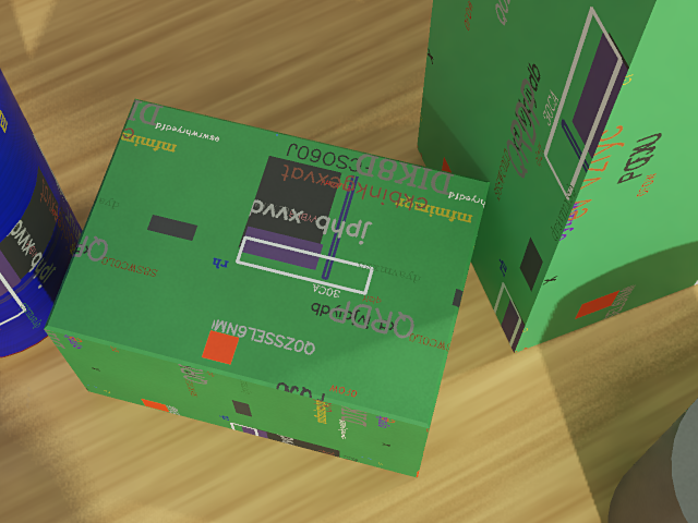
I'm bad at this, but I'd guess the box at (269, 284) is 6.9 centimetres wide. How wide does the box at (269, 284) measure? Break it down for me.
Distance from the camera: about 26.7 cm
Edges: (79, 238), (452, 329)
Apparent size = sqrt((452 - 79)^2 + (329 - 238)^2) = 384 px
Focal length: about 1160 px
Physical size = distance from the camera * apparent size / focal length = 26.7 * 384 / 1160 = 8.8 cm
